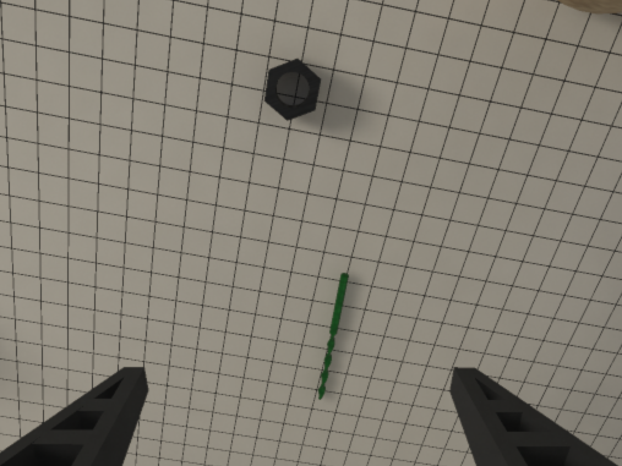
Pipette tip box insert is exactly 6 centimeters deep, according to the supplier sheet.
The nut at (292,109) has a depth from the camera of 14 centimeters.
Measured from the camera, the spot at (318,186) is 15.8 centimeters away.
